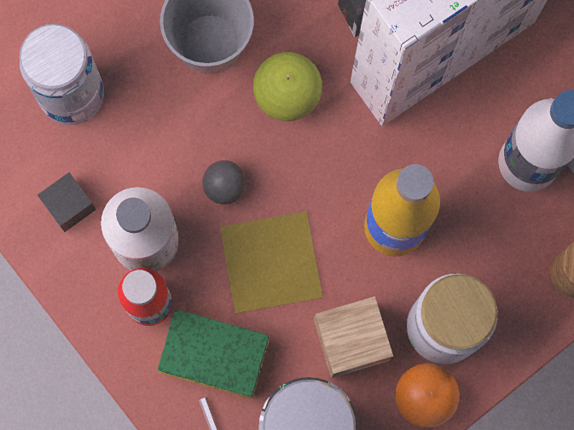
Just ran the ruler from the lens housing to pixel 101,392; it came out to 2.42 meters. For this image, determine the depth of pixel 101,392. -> 2.42 meters
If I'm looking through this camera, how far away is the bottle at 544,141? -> 1.53 meters
